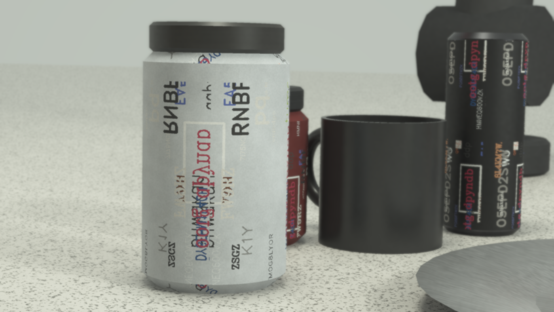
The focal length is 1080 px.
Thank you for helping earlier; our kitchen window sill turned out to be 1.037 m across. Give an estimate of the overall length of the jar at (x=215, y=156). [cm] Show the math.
Depth ≈ 52.6 cm
Opposite edges: (213, 294), (217, 22)
Apparent size = √((217 − 213)² + (294 − 22)²) = 272 px
Real size = depth × apparent size ÷ focal length = 52.6 × 272 ÷ 1080 = 13.2 cm
